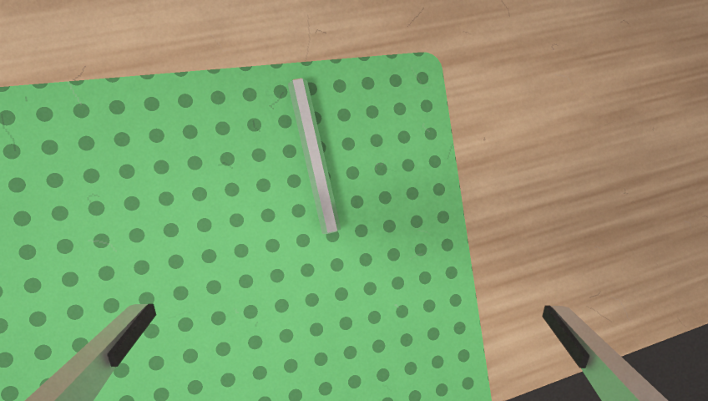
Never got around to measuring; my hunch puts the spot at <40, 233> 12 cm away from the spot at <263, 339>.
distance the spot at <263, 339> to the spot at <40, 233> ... 11 cm
